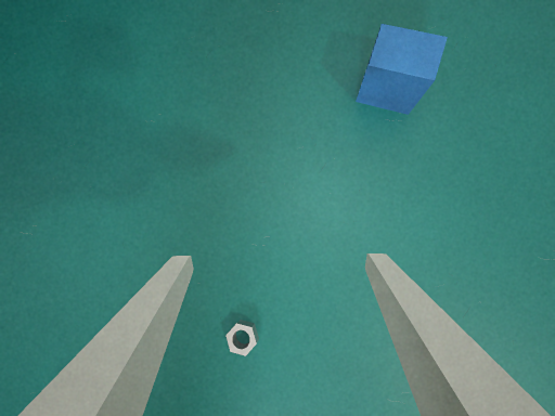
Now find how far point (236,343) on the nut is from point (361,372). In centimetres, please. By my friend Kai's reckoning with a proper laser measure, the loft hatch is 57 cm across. Roughly 12 cm.
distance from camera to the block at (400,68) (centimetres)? Roughly 22 cm.
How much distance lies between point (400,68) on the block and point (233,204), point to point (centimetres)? Roughly 19 cm.
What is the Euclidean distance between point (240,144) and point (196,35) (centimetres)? Roughly 15 cm.
